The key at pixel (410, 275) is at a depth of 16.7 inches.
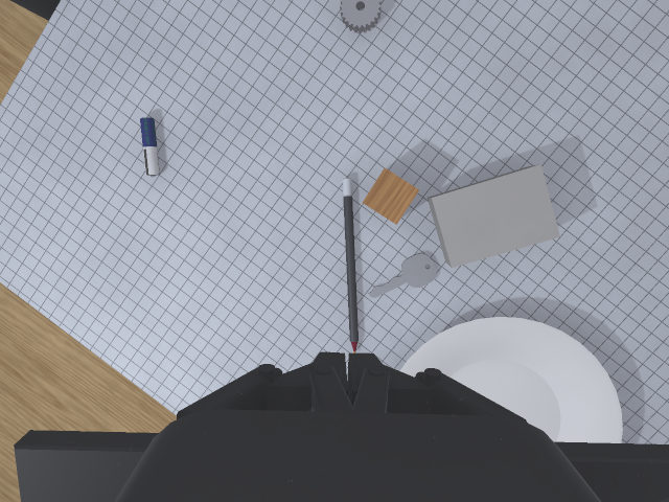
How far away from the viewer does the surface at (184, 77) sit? It's 16.7 inches away.
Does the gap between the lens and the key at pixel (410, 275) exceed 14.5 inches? yes
